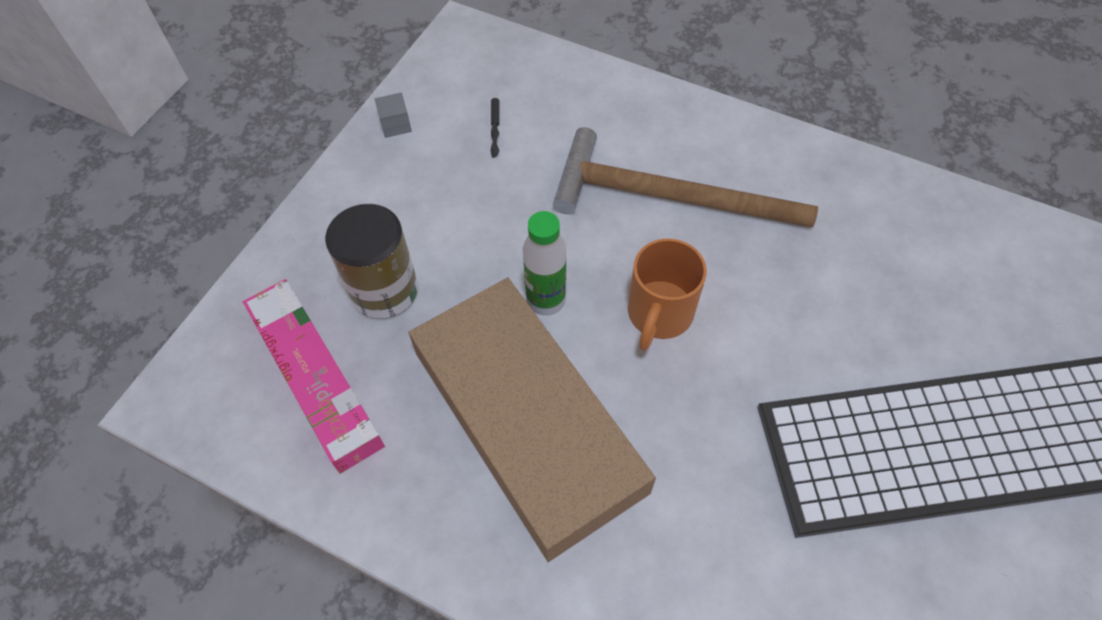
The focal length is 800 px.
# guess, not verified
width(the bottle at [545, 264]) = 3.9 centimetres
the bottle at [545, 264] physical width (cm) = 4.1
